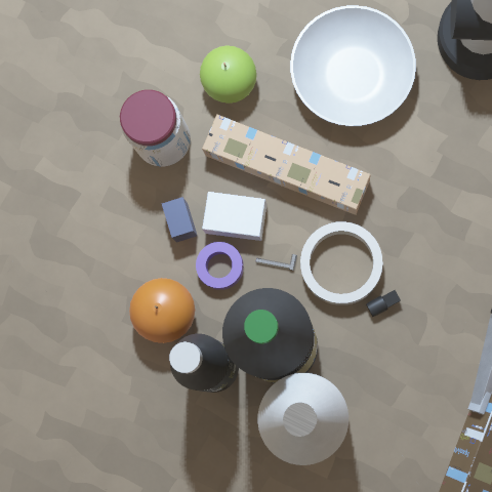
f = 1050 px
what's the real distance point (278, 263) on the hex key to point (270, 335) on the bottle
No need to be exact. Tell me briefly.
Approximately 32 centimetres.
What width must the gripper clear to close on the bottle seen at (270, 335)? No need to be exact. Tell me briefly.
Close to 9 centimetres.
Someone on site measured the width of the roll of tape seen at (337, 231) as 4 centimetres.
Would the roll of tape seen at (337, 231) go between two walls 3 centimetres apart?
No
